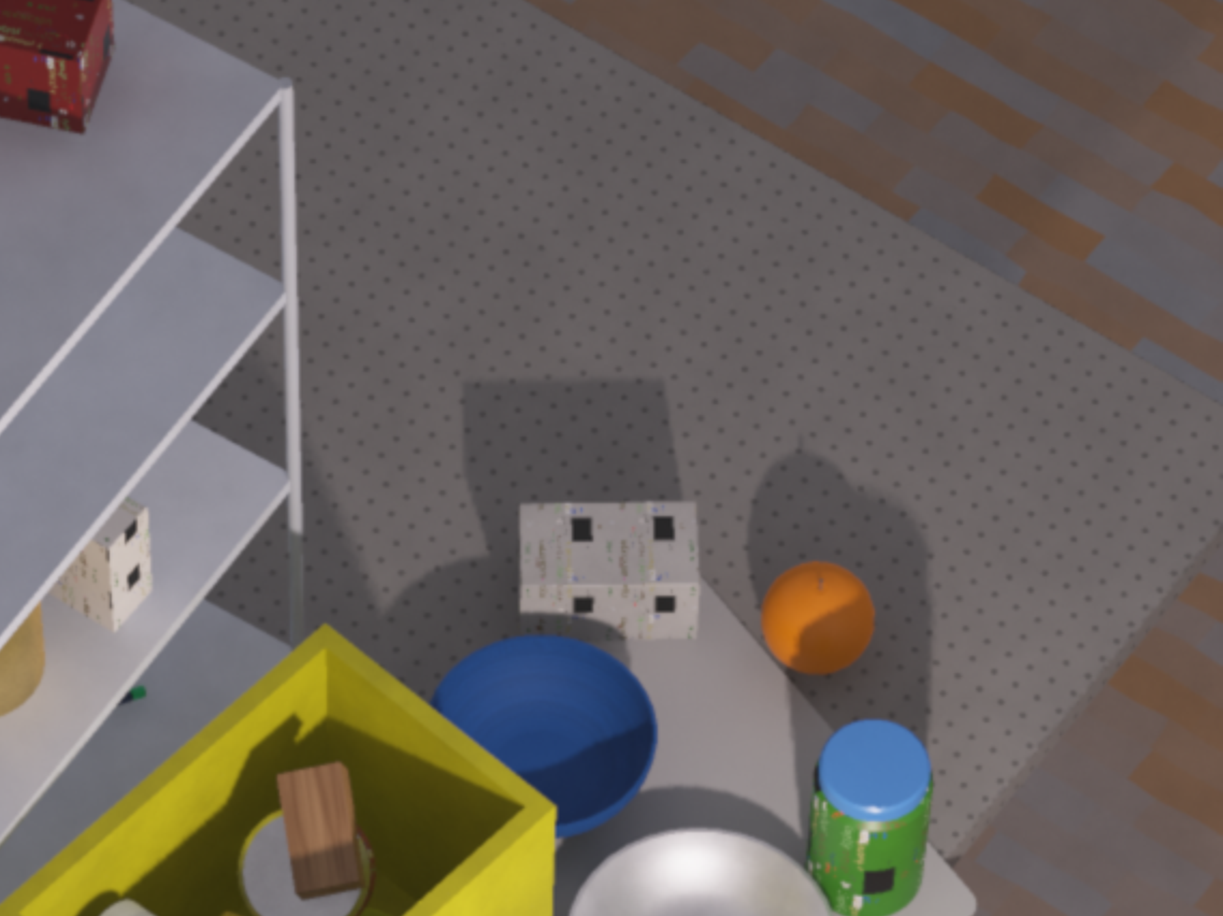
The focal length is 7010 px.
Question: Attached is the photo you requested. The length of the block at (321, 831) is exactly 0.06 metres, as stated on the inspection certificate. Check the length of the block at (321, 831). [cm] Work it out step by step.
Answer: Physical span ≈ 6.0 cm (from the question)
Answer: 6.0 cm
